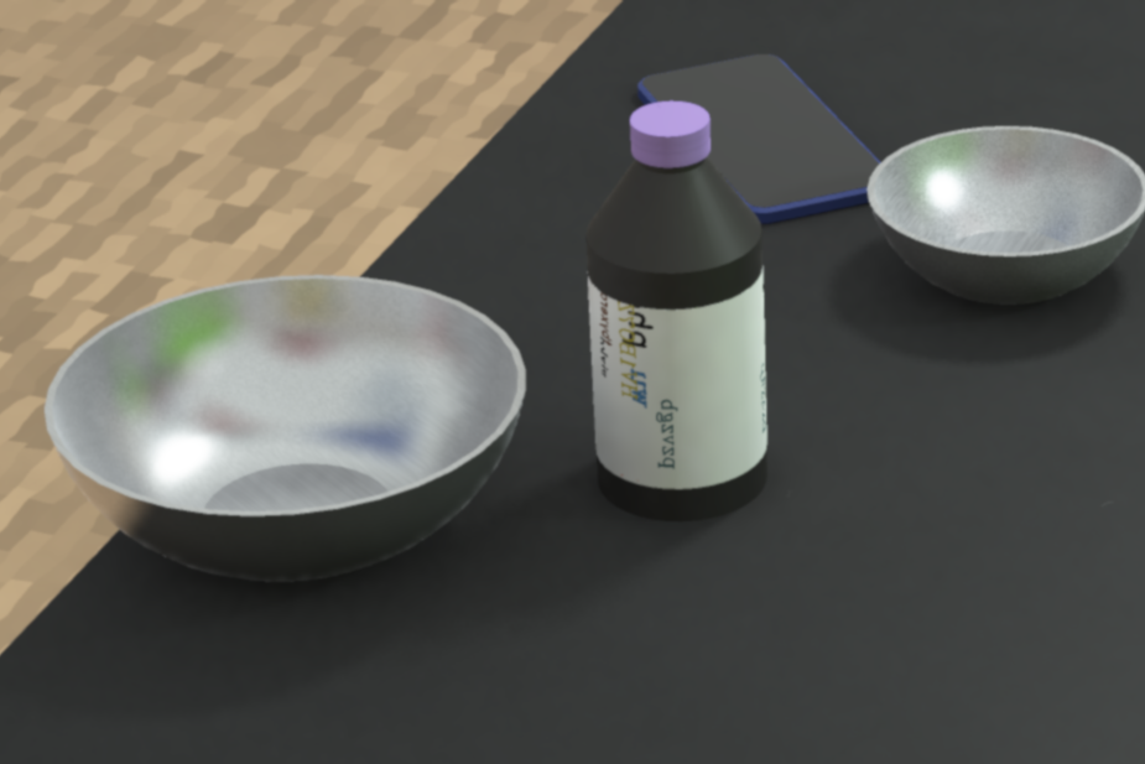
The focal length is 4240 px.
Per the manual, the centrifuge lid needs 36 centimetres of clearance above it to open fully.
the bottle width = 7 centimetres
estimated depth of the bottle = 161 centimetres
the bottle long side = 17 centimetres
